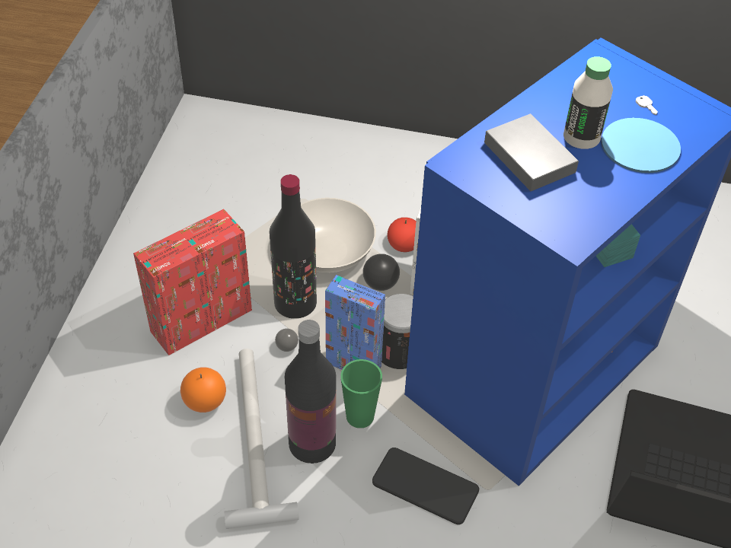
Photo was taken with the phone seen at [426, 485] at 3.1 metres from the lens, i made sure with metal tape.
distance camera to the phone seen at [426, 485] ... 3.1 metres.
